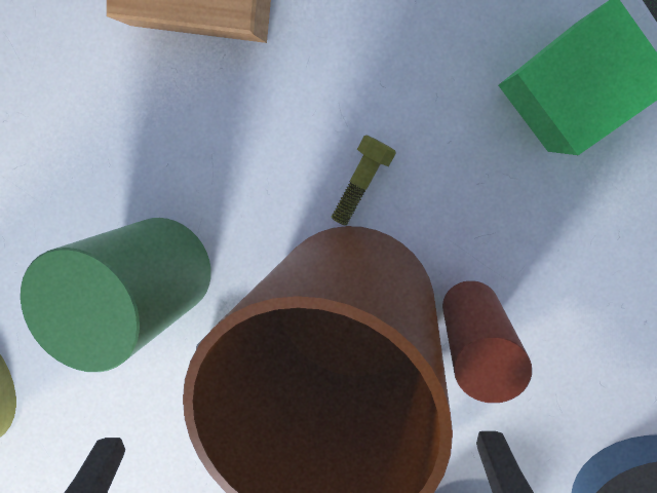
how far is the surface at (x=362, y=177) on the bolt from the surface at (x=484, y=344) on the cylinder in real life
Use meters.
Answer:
approx. 0.076 m
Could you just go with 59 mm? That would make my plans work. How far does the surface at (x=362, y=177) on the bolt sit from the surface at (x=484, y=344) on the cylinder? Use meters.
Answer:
approx. 0.076 m
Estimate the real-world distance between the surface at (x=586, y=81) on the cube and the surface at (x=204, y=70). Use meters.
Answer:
approx. 0.141 m
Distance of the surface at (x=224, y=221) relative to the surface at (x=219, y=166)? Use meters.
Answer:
approx. 0.024 m
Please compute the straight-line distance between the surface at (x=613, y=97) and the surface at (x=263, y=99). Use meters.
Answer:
approx. 0.124 m
